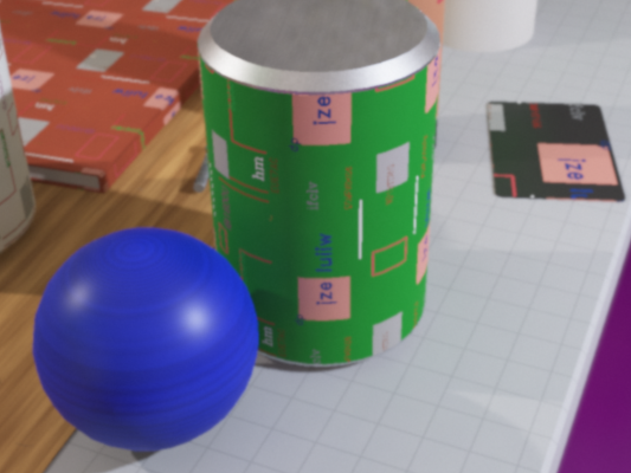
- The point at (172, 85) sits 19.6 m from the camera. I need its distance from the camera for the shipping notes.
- It looks closer to 19.6 inches, so I'd double-check that 19.6 m.
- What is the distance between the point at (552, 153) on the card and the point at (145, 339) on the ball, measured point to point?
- 9.7 inches
